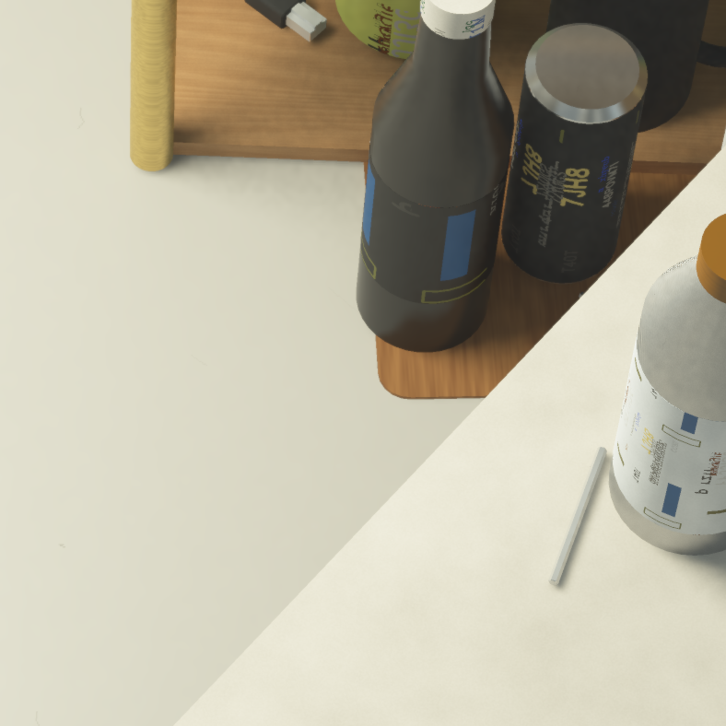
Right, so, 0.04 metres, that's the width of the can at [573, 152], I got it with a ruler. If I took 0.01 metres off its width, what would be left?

0.03 metres

